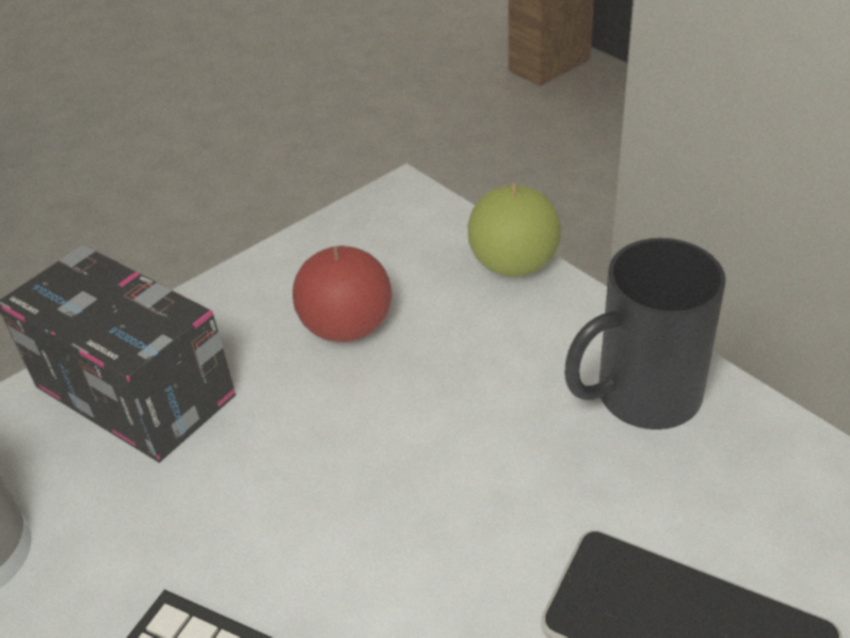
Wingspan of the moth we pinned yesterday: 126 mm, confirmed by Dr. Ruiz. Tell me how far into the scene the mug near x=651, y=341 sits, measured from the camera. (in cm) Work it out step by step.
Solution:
Physical span ≈ 7.6 cm
Edge pixels: (605, 307), (711, 358)
Apparent span = √((711 − 605)² + (358 − 307)²) = 118 px
Focal length ≈ 990 px
Distance from the camera = focal length × physical span ÷ apparent span = 990 × 7.6 ÷ 118 = 63.8 cm
